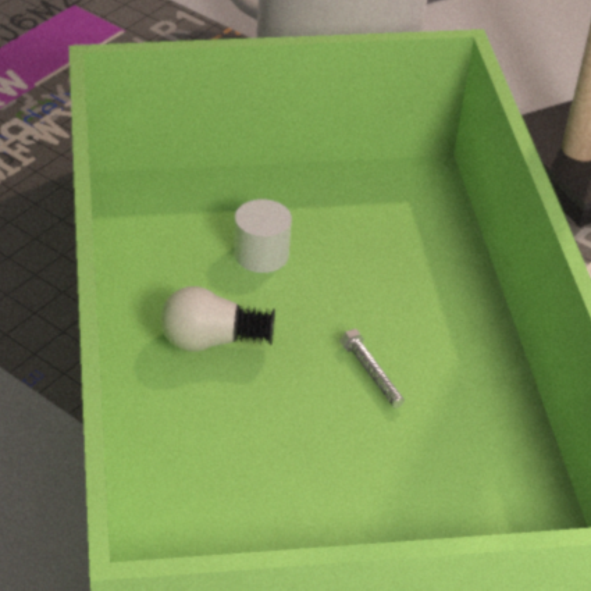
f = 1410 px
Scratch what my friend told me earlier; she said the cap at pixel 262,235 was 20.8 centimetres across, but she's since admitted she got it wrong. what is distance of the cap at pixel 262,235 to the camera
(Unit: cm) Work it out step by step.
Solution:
Real size ≈ 2.5 cm
Edges: (236, 234), (290, 237)
Size in pixels = √((290 − 236)² + (237 − 234)²) = 54 px
Distance = focal length × real size ÷ size in pixels = 1410 × 2.5 ÷ 54 = 65.3 cm
